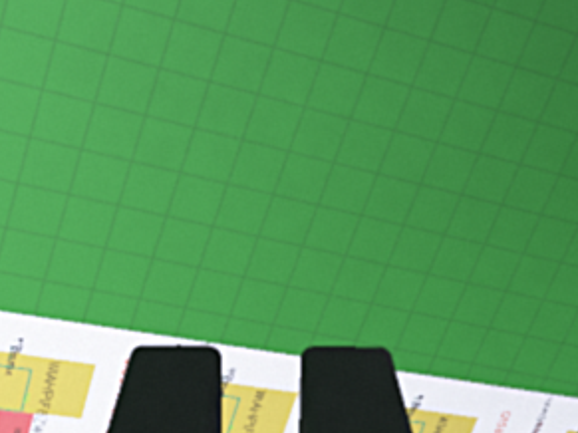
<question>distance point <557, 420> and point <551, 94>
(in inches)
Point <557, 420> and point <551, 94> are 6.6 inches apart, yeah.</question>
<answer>6.6 inches</answer>
